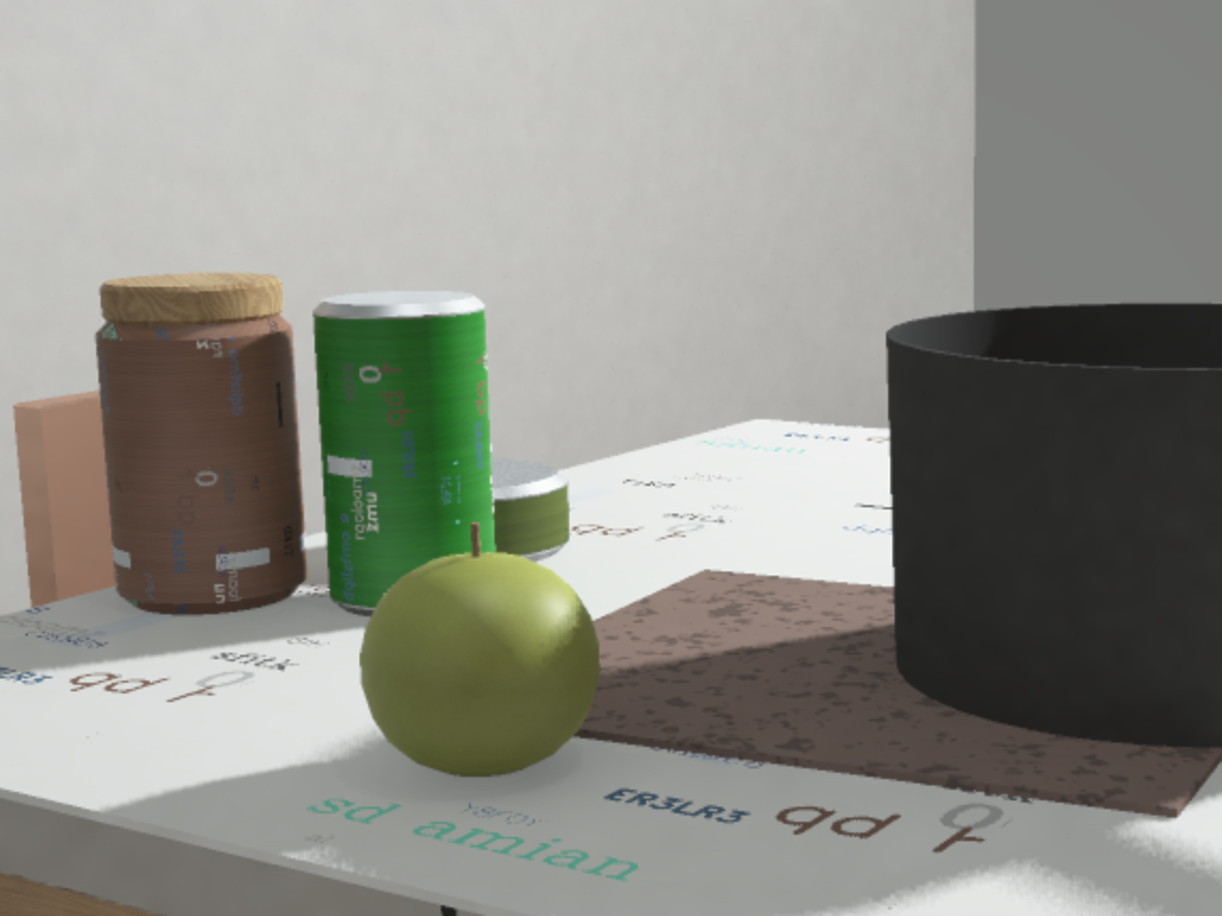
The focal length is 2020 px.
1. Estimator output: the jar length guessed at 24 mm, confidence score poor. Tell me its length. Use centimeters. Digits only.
13.1
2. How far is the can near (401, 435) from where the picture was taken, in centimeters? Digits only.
76.8
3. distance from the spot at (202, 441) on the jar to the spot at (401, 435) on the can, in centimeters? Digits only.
7.9
